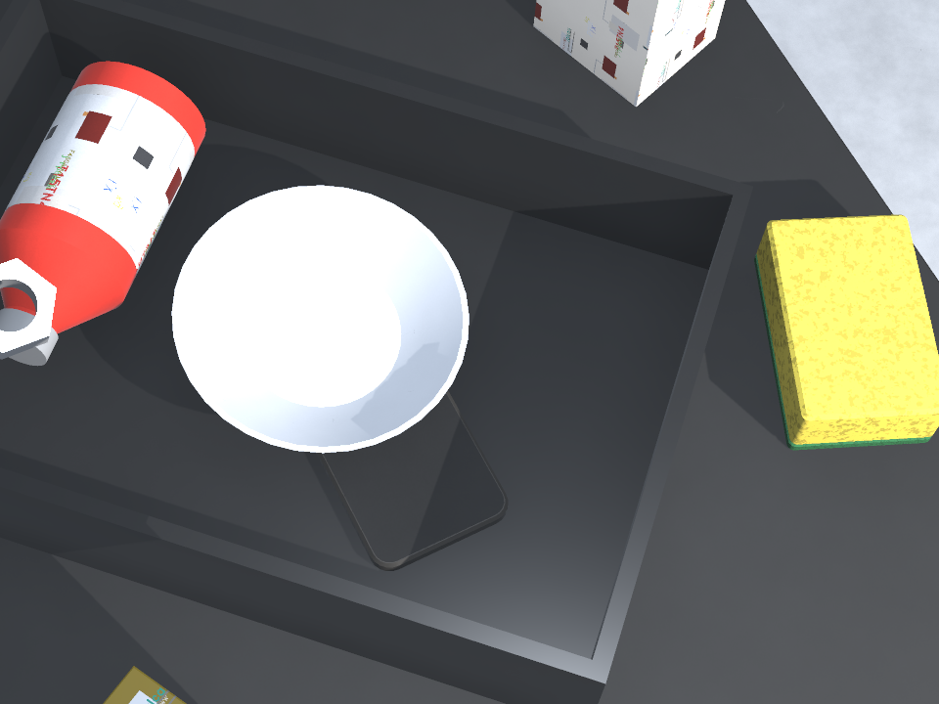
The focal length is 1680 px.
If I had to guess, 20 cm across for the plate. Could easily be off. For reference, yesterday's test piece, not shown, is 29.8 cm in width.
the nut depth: 76.3 cm.
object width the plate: 14.2 cm.
